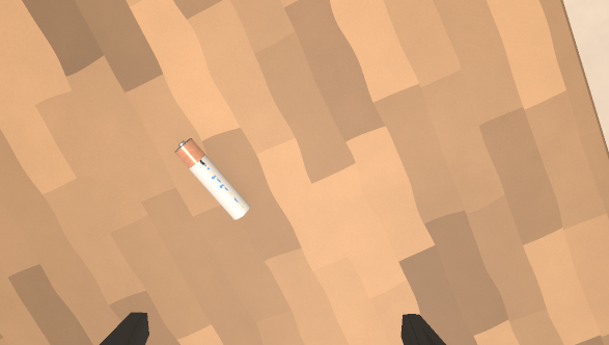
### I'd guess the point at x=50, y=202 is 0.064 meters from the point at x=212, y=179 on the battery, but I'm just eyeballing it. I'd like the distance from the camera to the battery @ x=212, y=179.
The battery @ x=212, y=179 has a depth from the camera of 0.243 meters.

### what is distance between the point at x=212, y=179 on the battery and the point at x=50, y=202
The vector from the point at x=212, y=179 on the battery to the point at x=50, y=202 has a length of 0.084 meters.

